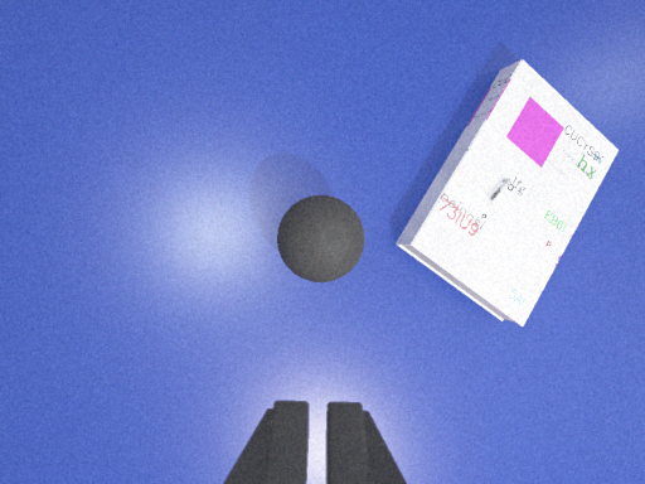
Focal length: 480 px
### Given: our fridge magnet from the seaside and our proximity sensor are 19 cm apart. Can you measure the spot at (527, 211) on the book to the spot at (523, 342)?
13 cm

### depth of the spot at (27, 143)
33.9 cm

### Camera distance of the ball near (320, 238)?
33.7 cm

